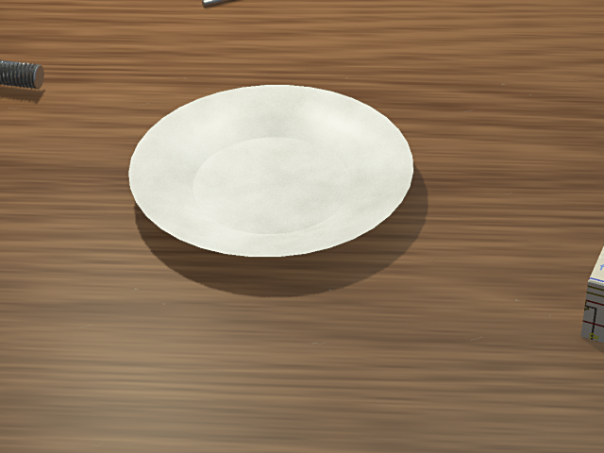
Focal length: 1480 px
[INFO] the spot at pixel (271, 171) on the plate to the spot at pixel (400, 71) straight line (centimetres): 13.5
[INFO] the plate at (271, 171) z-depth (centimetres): 86
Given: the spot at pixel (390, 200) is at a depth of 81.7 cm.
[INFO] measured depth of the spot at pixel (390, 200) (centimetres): 81.7
